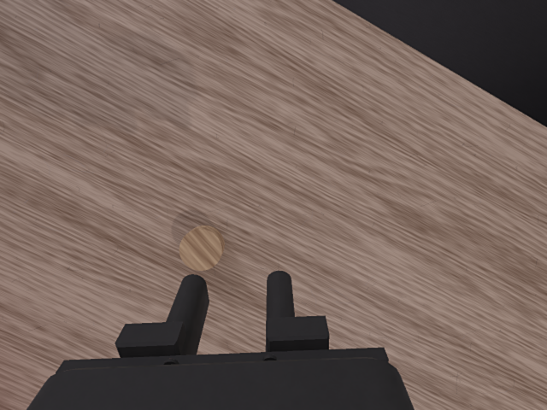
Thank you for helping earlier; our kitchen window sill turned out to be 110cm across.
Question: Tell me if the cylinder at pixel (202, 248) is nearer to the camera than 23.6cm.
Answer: no

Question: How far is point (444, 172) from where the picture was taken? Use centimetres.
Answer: 31.2

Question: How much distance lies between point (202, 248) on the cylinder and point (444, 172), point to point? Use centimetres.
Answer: 24.6

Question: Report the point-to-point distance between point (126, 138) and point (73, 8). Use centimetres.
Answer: 12.2

